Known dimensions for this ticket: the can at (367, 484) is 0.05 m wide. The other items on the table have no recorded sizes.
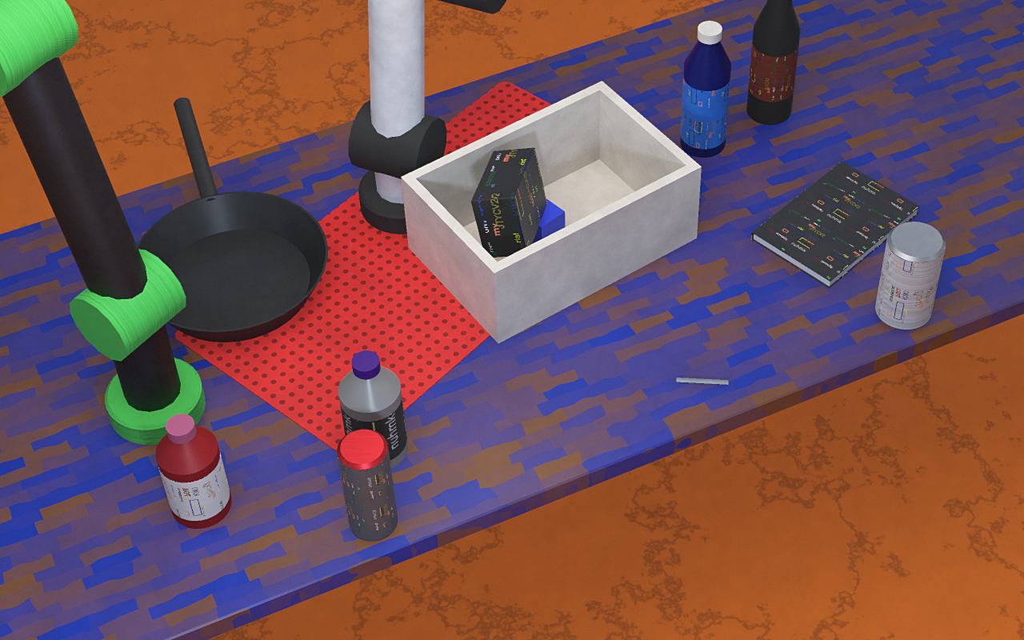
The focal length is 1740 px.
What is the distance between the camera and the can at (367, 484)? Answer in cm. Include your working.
Actual span = 5.0 cm, as given
Edge pixels: (343, 489), (392, 481)
Apparent span = √((392 - 343)² + (489 - 481)²) = 50 px
Distance = focal length × actual span / apparent span = 1740 × 5.0 / 50 = 174.0 cm
